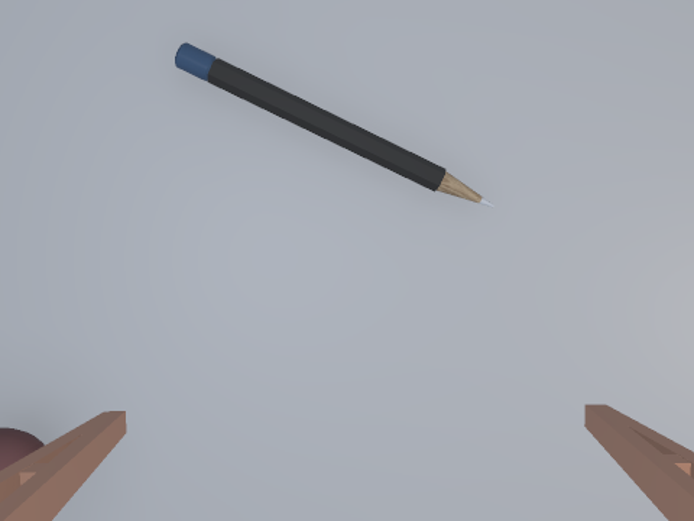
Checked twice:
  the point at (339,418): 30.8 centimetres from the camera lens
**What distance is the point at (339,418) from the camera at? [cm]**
30.8 centimetres

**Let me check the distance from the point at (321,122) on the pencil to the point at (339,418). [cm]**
14.6 centimetres

